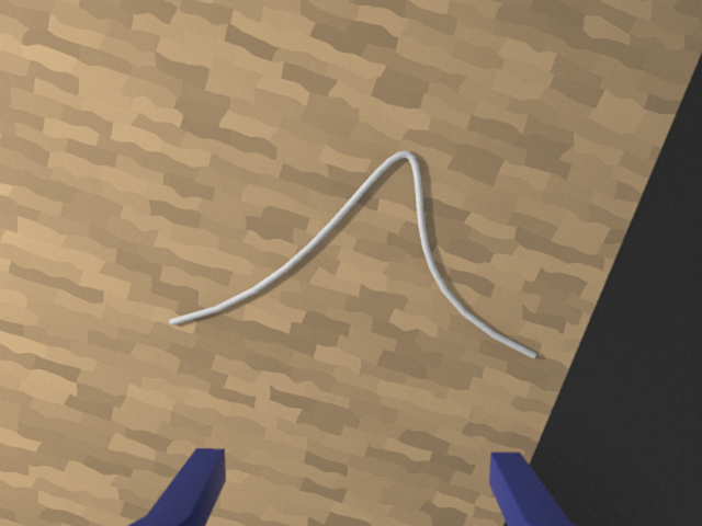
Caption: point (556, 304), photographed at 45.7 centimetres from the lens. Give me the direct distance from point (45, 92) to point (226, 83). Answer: 16.6 centimetres.
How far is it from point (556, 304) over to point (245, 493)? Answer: 37.5 centimetres.
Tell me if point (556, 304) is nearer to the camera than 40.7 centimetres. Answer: Nope.
